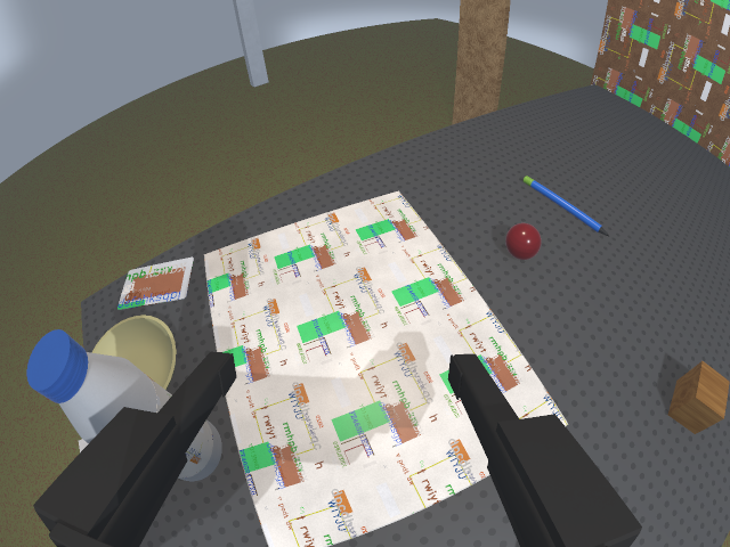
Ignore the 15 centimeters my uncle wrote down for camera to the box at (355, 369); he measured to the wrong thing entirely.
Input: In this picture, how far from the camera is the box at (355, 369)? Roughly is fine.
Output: 22 centimeters
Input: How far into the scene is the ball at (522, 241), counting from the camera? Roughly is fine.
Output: 29 centimeters
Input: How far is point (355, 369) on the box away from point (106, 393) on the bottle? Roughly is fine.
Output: 15 centimeters
